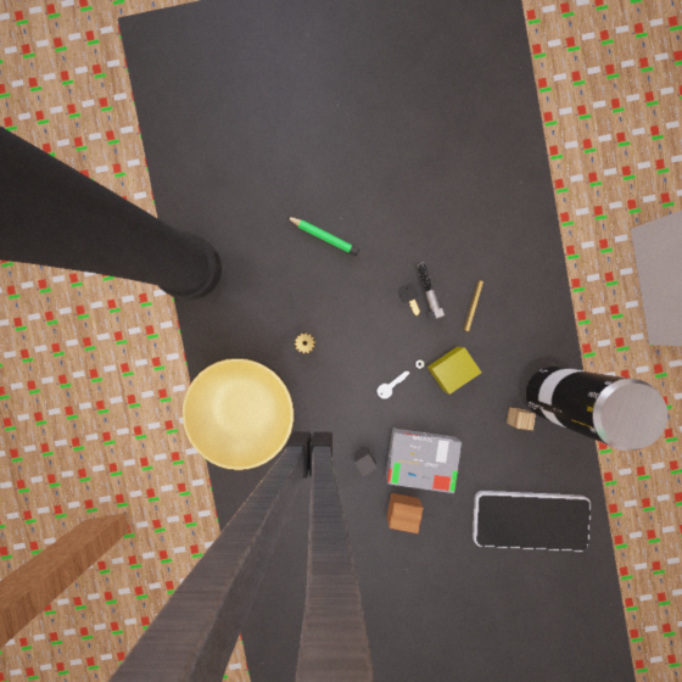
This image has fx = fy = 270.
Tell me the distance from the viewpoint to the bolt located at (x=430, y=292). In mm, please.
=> 362 mm
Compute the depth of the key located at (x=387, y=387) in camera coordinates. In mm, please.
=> 378 mm
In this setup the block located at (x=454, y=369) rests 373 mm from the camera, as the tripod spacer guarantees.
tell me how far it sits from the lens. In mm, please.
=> 373 mm
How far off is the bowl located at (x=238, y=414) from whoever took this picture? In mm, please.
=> 398 mm
